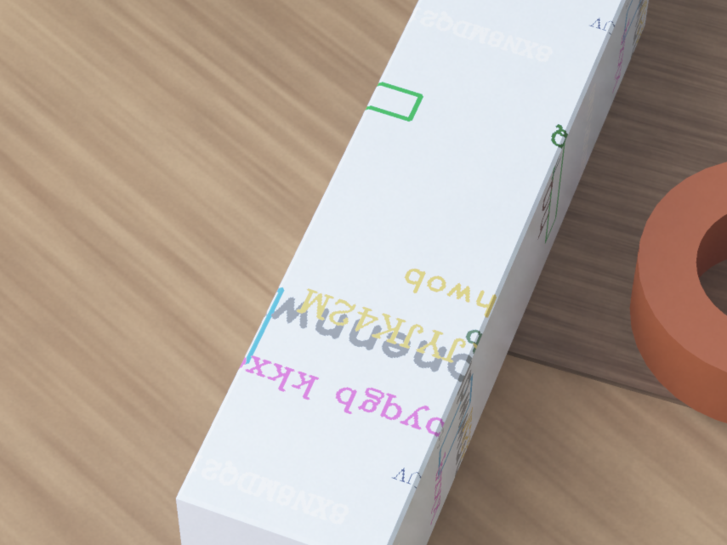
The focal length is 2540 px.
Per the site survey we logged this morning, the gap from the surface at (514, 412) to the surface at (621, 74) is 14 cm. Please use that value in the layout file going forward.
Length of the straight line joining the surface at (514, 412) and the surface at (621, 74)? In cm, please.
14 cm
